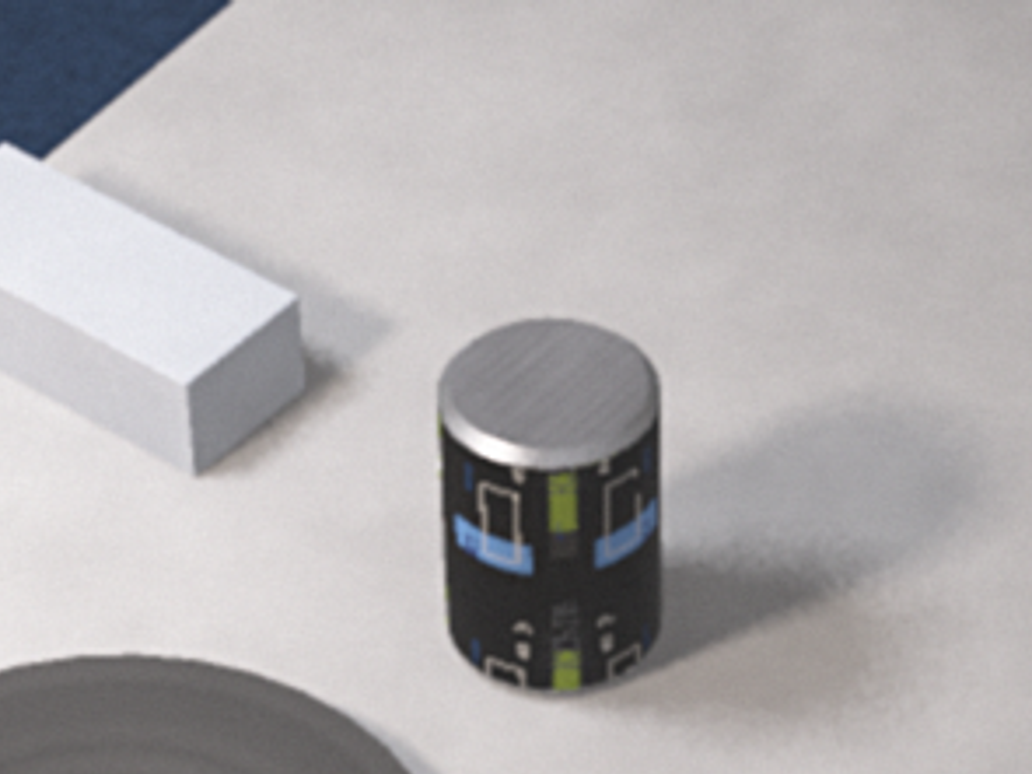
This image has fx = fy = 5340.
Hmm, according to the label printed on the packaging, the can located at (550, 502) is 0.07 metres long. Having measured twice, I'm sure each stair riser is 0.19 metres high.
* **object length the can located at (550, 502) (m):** 0.07
